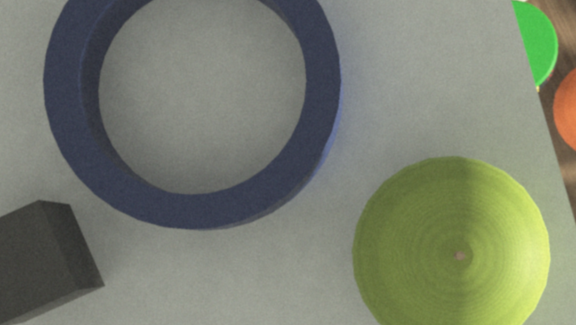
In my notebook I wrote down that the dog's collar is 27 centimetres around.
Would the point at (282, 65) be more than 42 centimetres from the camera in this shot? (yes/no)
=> no
